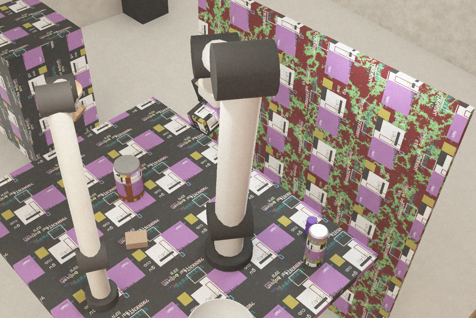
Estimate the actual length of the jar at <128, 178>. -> 0.15 metres
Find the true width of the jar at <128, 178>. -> 0.08 metres
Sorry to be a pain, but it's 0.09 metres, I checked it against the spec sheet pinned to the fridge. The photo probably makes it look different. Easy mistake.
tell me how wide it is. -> 0.09 metres
